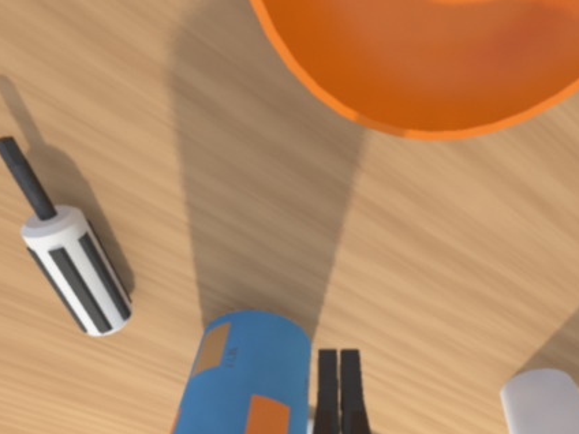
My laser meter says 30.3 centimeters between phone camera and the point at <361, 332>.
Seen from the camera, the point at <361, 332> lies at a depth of 30.3 centimeters.
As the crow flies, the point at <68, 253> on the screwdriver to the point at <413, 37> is 21.9 centimeters.
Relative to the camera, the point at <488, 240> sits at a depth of 24.5 centimeters.
